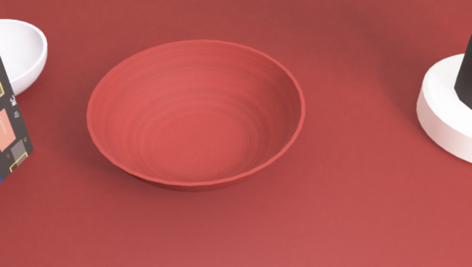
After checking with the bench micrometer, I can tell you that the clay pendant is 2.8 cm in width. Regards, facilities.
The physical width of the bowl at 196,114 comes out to 18 cm.
